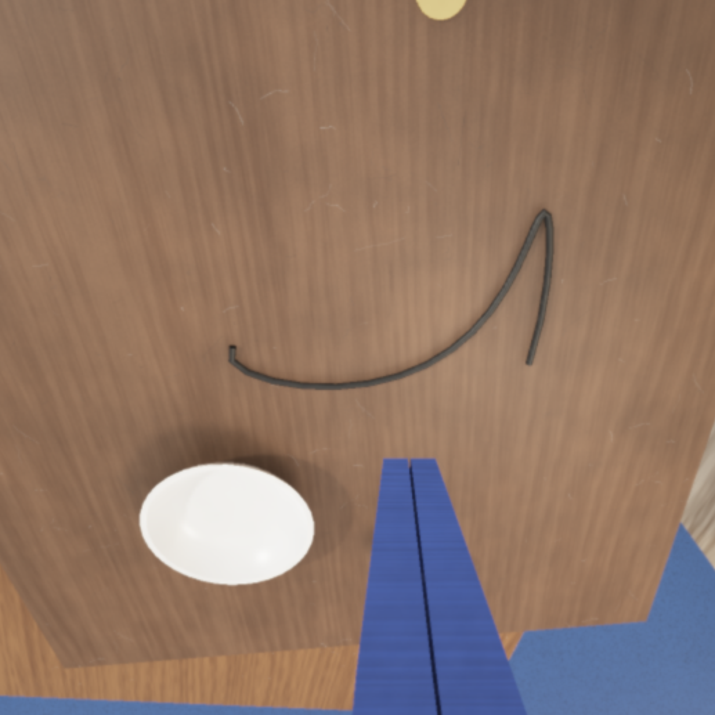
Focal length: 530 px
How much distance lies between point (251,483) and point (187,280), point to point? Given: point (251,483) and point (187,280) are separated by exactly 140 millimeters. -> 140 millimeters
